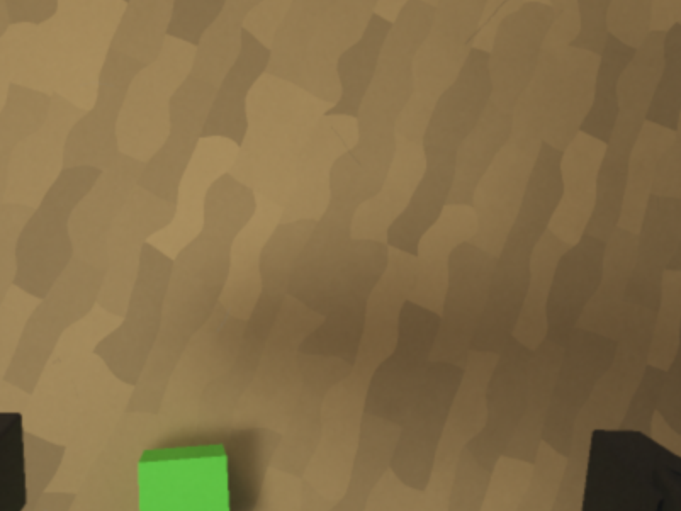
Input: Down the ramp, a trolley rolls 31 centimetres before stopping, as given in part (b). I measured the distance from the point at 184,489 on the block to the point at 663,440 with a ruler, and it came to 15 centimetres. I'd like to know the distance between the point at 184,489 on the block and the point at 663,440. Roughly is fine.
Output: You said it's 15 centimetres.
